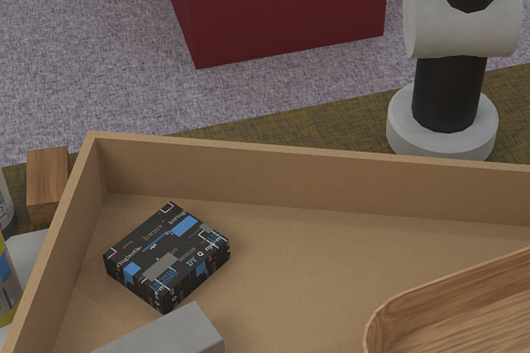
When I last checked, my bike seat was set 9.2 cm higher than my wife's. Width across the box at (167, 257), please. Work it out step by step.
Depth ≈ 77.8 cm
Endpoints: (129, 289), (204, 223)
Span in the image = √((204 - 129)² + (289 - 223)²) = 100 px
Focal length ≈ 890 px
Actual span = depth · span in the image / focal length = 77.8 · 100 / 890 = 8.7 cm
